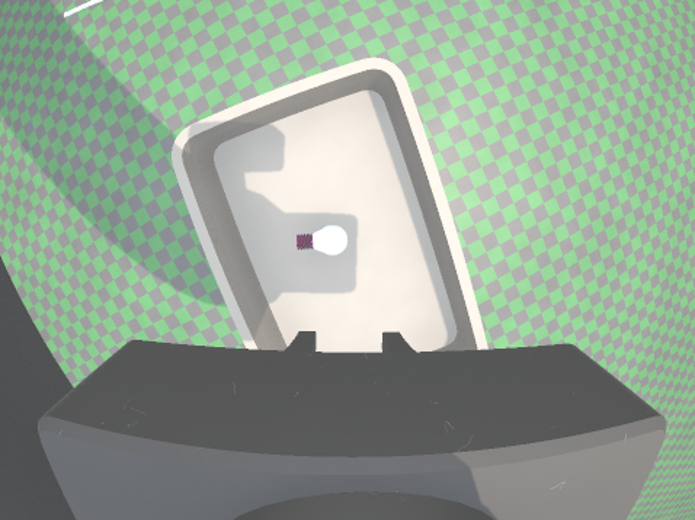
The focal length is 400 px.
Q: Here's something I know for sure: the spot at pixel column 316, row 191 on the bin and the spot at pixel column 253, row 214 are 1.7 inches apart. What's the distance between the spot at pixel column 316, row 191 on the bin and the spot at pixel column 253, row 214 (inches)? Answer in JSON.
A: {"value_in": 1.7}
